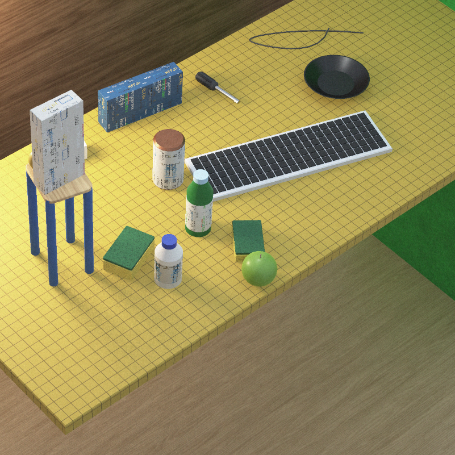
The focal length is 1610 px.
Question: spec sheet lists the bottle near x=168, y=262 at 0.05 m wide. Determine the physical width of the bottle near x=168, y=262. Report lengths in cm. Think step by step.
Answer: Real size ~ 5.0 cm (your figure)
So the width is 5.0 cm.
